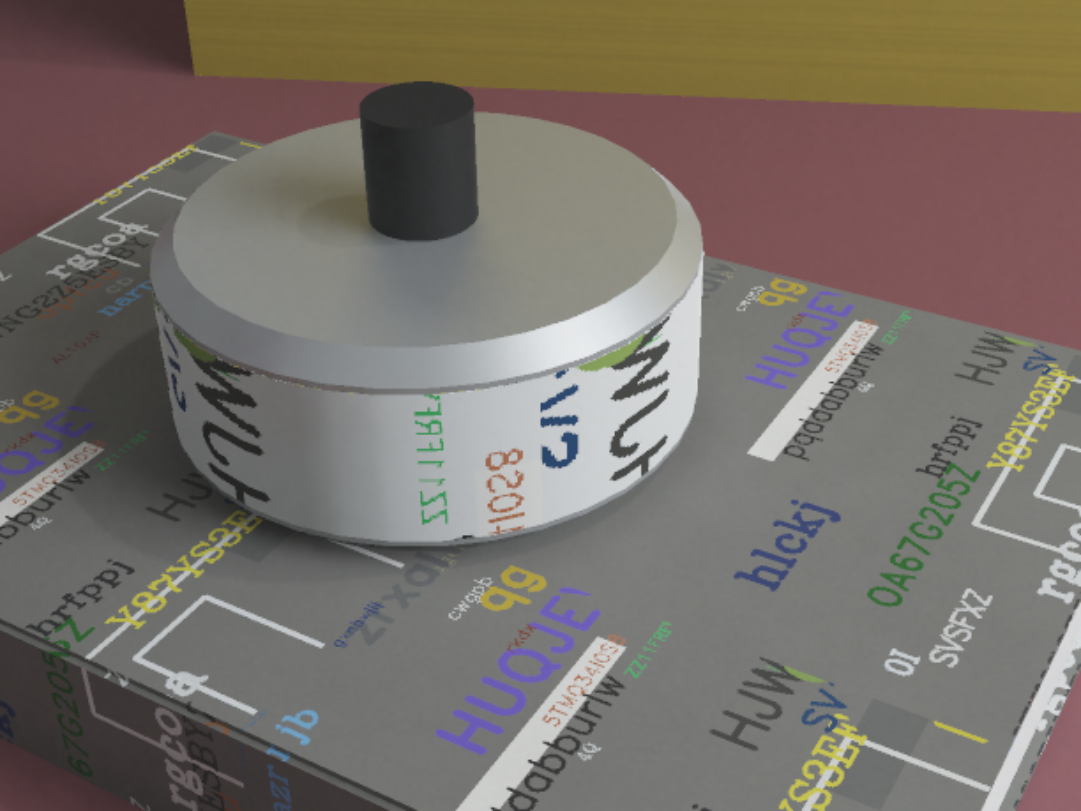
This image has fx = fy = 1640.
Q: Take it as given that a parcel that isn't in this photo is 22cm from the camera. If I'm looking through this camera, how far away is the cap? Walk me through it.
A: True size ~ 1.7 cm
Edge pixels: (363, 166), (476, 156)
Size in the image = sqrt((476 - 363)**2 + (166 - 156)**2) = 113 px
Distance = focal length * true size / size in the image = 1640 * 1.7 / 113 = 24.7 cm
